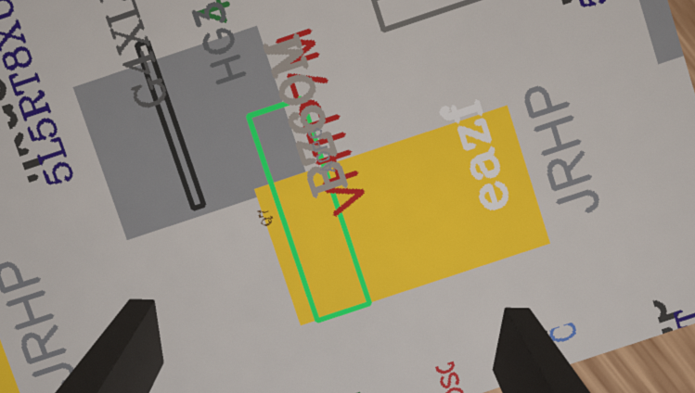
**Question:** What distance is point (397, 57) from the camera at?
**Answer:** 16.2 centimeters

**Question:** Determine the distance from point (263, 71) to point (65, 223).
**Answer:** 8.7 centimeters

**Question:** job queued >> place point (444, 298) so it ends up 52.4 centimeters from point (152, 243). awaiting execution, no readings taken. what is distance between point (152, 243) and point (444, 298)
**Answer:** 10.3 centimeters

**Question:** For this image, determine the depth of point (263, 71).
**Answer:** 16.1 centimeters

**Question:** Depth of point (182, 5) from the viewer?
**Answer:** 15.9 centimeters

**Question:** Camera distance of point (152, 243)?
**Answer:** 16.1 centimeters

